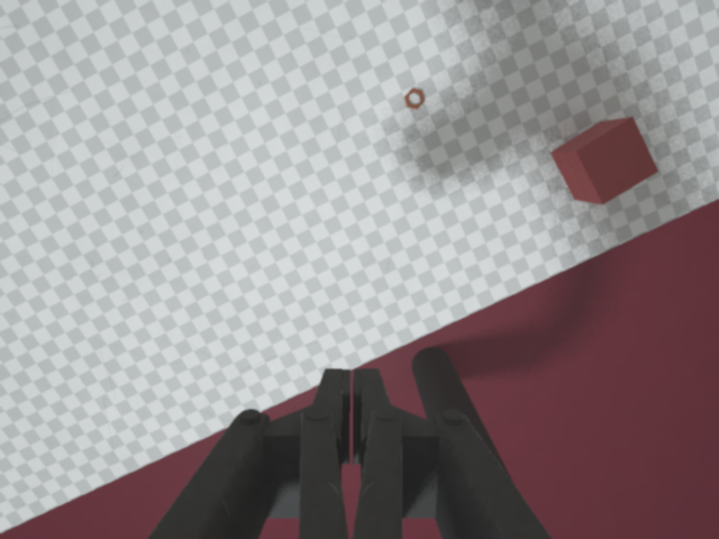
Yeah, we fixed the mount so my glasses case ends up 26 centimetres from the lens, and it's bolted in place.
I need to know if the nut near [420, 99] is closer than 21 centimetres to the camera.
No
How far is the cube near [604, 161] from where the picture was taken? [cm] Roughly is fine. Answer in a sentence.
That's 31 centimetres.
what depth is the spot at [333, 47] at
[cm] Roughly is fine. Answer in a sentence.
That's 33 centimetres.
